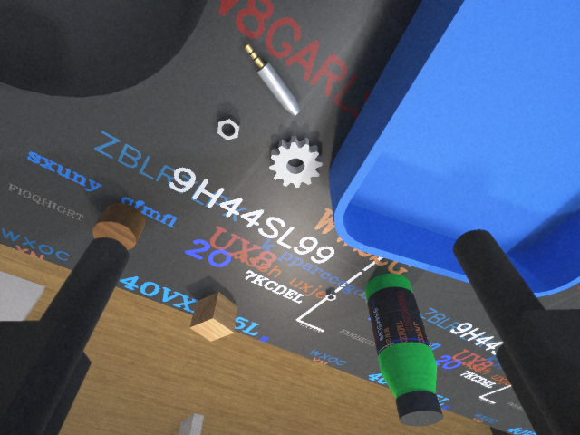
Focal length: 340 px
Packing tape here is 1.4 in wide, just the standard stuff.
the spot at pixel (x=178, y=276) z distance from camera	12.5 in.
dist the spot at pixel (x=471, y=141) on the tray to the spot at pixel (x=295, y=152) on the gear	4.5 in.
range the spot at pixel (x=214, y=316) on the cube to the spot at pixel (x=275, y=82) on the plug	8.5 in.
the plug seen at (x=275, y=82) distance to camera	7.5 in.
